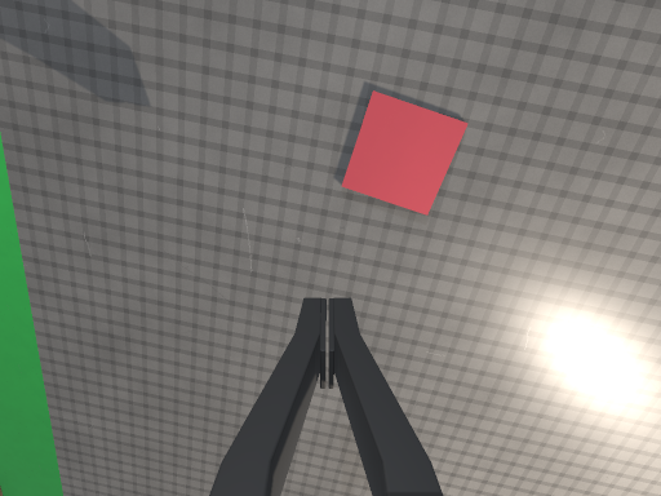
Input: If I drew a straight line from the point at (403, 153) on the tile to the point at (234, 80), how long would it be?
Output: 10.7 cm
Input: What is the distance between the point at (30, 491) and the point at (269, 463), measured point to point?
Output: 221.4 cm
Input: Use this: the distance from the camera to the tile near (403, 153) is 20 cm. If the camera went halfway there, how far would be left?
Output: 10 cm
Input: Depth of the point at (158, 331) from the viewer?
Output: 27.2 cm
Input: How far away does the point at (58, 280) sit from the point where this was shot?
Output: 26.3 cm
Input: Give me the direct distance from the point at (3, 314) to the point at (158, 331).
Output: 135.5 cm
